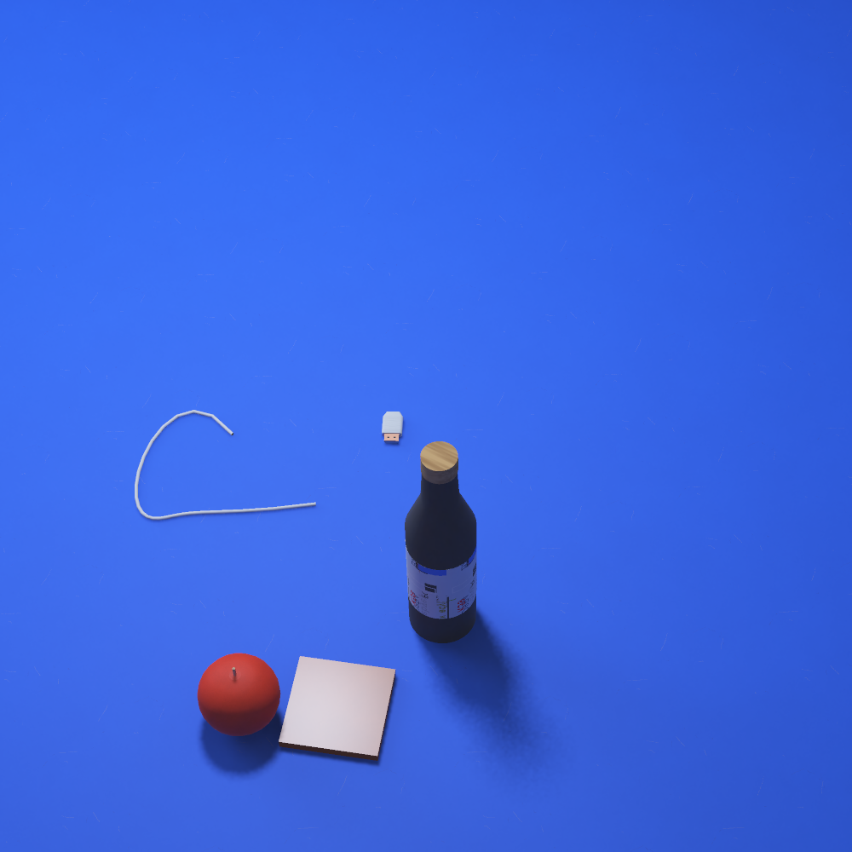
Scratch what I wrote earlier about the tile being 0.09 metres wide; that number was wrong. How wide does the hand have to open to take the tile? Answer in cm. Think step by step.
Depth ~ 151.4 cm
Edge pixels: (289, 700), (386, 715)
Size in pixels = sqrt((386 - 289)**2 + (715 - 700)**2) = 98 px
Focal length ~ 1770 px
True size = depth * size in pixels / focal length = 151.4 * 98 / 1770 = 8.4 cm
